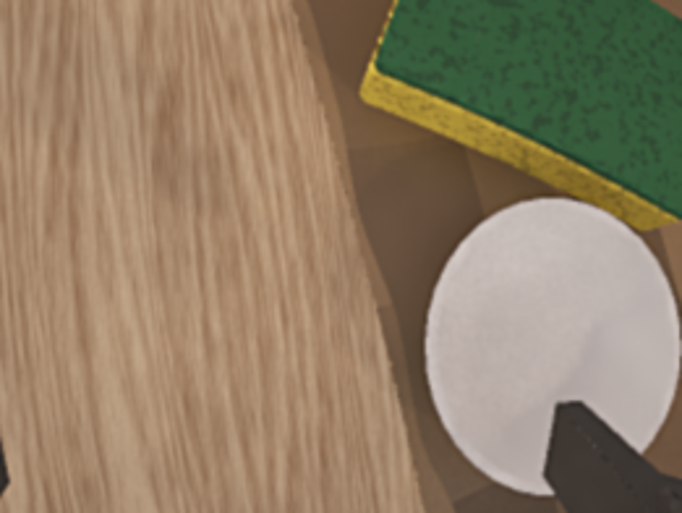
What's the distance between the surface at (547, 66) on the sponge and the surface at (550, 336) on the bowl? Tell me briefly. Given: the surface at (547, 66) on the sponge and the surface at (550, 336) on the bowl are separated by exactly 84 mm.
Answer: It's 84 mm, as stated.
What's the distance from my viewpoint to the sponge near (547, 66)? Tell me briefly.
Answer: The depth is 183 mm.
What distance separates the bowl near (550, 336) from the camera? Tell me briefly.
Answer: 197 mm.
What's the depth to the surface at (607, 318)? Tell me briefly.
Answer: 197 mm.
